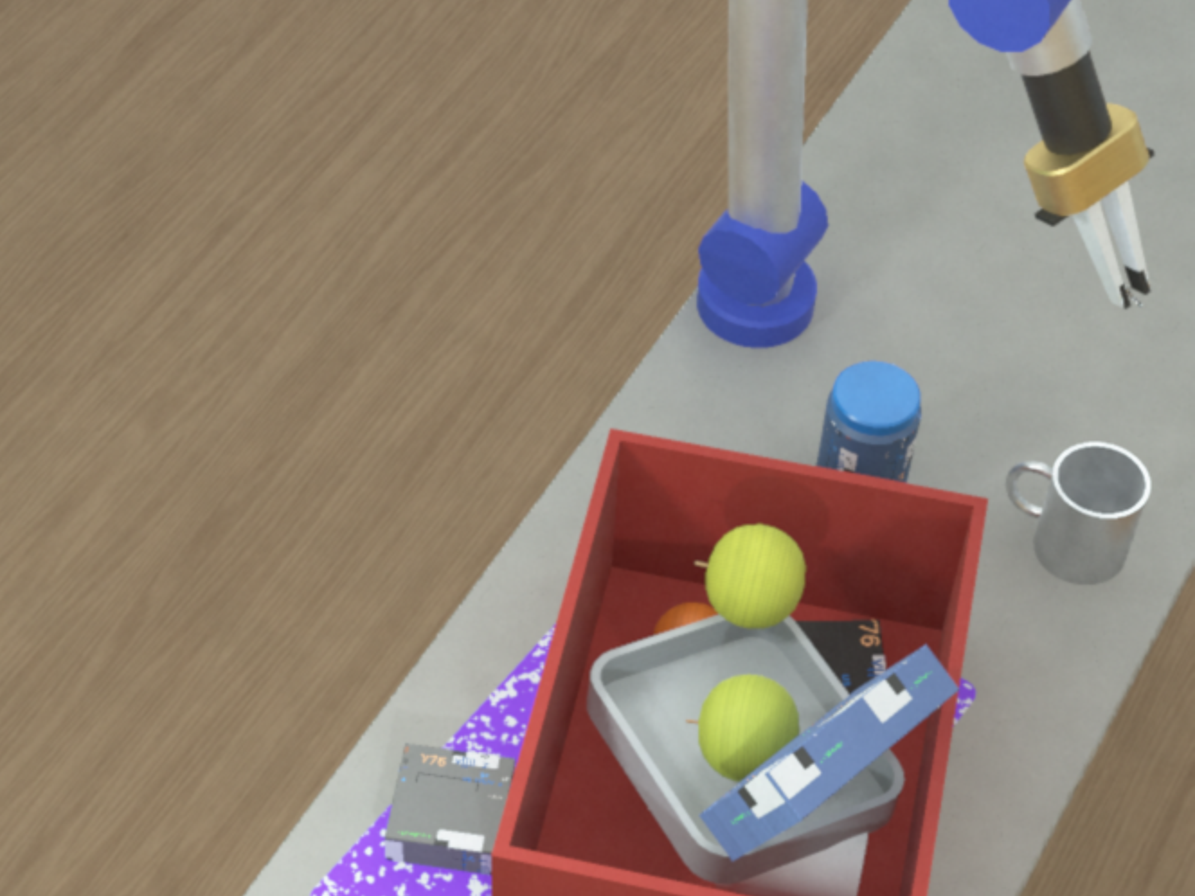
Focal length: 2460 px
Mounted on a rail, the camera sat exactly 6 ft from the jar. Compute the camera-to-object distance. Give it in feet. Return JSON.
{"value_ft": 6}

